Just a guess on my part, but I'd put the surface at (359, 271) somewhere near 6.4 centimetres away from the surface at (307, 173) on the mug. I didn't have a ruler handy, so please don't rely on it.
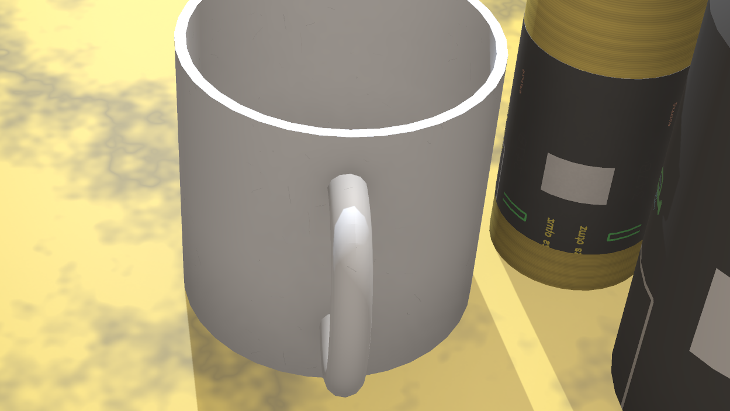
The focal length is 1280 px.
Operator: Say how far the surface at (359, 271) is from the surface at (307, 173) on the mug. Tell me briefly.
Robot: Close to 3.2 centimetres.
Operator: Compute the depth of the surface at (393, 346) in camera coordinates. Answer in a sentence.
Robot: That's 35.7 centimetres.
